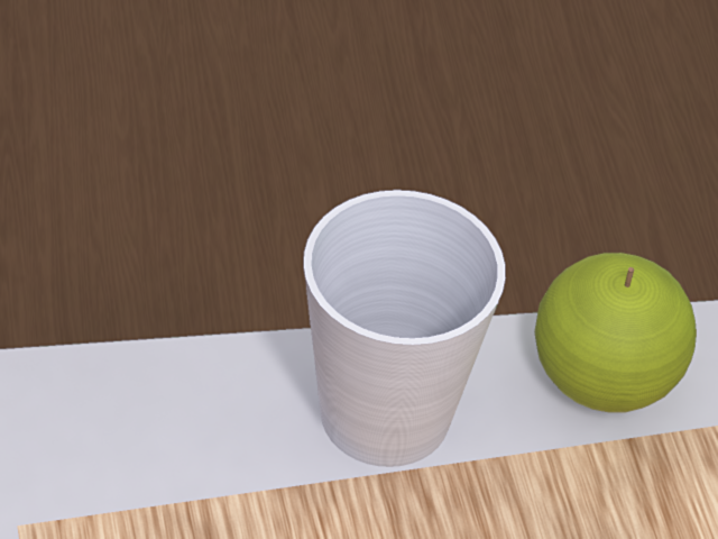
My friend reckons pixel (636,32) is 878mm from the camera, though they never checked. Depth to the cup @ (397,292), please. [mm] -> 932
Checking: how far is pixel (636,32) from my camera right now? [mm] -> 2346
